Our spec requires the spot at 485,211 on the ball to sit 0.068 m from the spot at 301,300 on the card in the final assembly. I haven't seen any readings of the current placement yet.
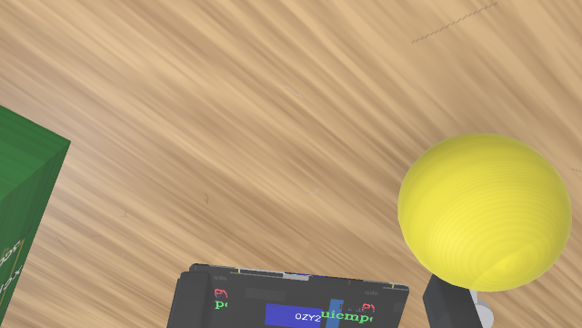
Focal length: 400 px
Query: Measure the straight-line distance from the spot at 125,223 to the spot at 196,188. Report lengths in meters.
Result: It's about 0.033 m.
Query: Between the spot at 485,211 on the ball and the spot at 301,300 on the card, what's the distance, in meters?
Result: I get 0.092 m.
